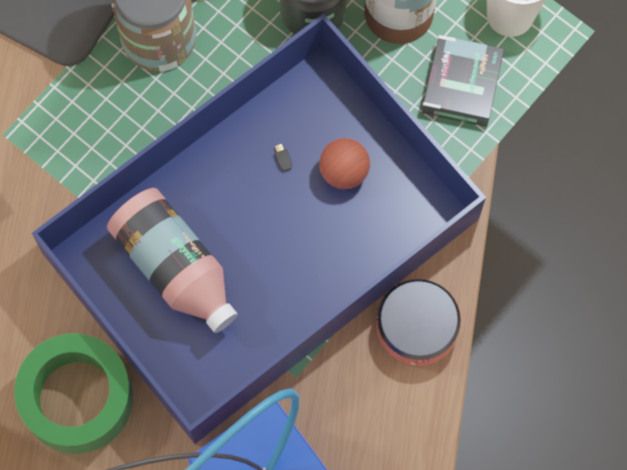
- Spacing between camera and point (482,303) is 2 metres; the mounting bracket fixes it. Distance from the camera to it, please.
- 2 metres
